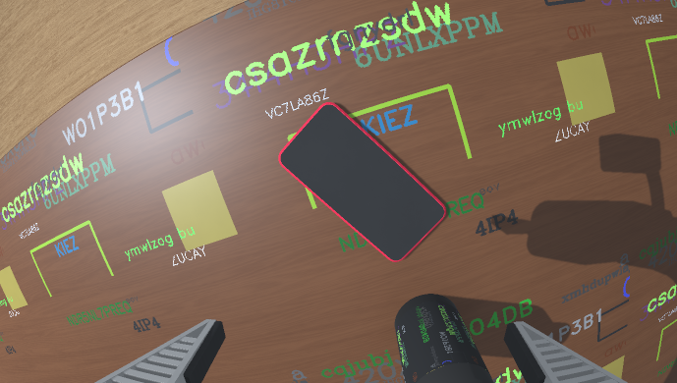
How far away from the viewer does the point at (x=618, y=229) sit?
around 29 cm

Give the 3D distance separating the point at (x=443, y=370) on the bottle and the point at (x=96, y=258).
around 37 cm

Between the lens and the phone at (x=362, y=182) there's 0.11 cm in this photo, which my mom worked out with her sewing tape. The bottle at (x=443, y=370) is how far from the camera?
around 21 cm

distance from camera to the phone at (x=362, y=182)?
About 29 cm, going by the photo. Is 0.11 cm a typo?

